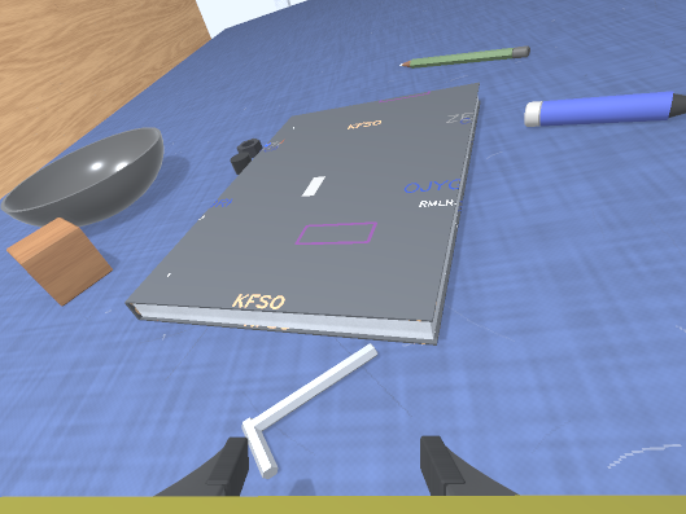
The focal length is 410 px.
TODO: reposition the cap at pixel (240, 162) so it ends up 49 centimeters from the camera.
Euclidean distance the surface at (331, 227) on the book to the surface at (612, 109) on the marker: 17.2 centimeters
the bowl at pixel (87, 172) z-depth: 40.3 centimeters
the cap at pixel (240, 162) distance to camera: 33.4 centimeters
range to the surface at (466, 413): 13.4 centimeters
